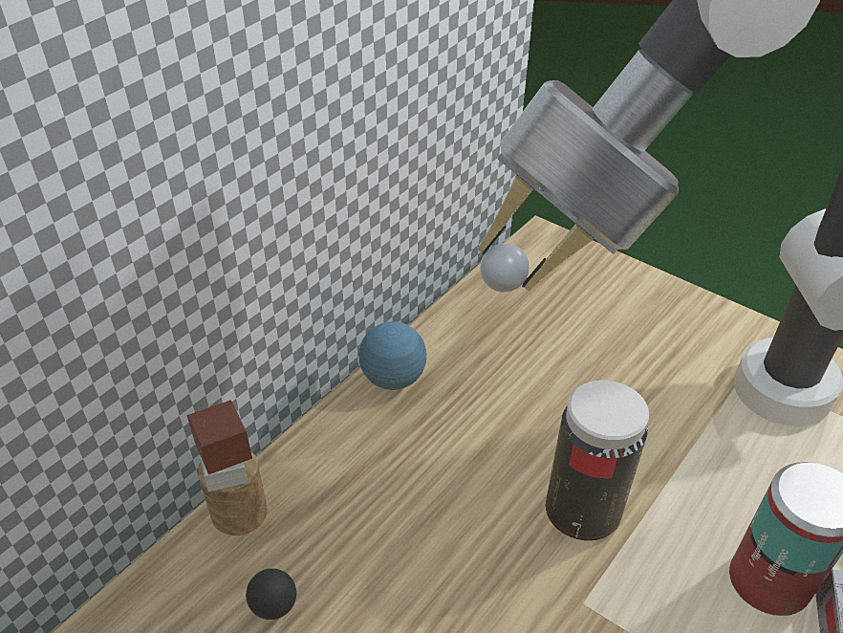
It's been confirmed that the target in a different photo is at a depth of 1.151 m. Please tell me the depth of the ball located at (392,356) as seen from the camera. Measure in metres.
The depth of the ball located at (392,356) is 0.809 m.

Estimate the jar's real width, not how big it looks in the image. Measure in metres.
The span of the jar from edge to edge is 0.062 m.

